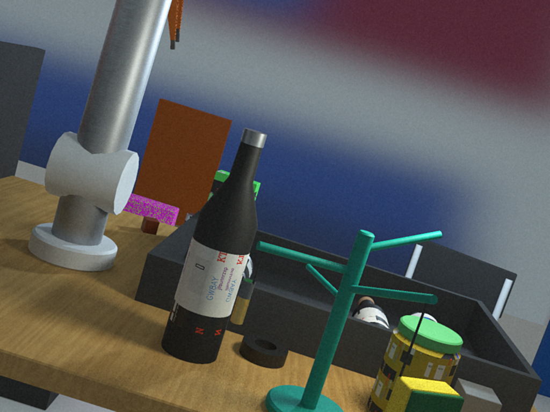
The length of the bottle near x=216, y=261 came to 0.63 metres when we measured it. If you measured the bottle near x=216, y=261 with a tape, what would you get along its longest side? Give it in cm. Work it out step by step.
Actual size = 63.0 cm (from the question)
There's nothing to calculate: the length is 63.0 cm.
